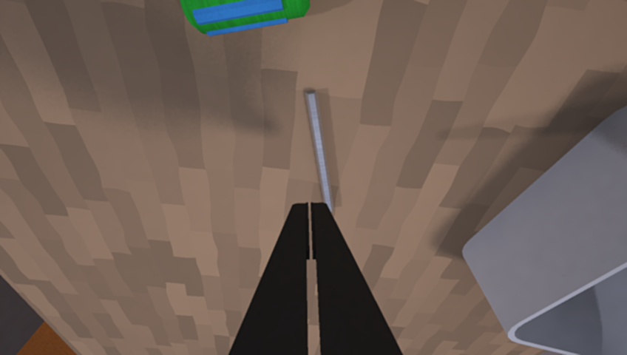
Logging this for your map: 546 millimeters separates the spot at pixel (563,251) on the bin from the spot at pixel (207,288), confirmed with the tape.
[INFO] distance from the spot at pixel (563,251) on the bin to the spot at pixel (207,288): 546 millimeters
